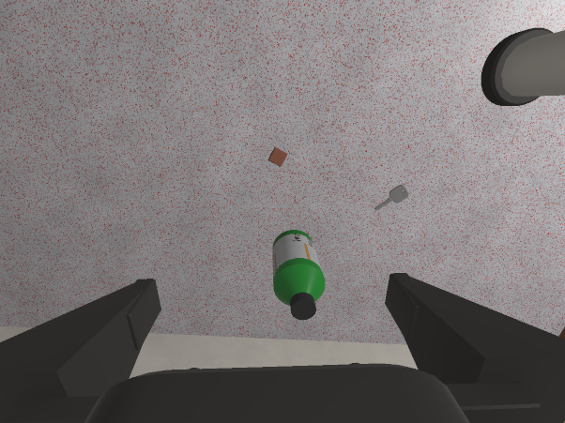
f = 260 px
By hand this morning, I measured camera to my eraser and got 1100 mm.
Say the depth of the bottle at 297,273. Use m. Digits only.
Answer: 0.329
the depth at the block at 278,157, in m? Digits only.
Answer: 0.37
